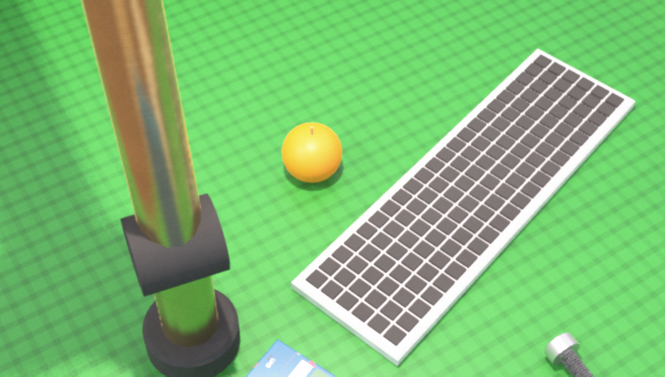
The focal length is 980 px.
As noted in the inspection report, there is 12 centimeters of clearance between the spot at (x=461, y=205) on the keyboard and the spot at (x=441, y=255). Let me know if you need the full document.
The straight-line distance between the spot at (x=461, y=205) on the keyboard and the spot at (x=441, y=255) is 12 centimeters.
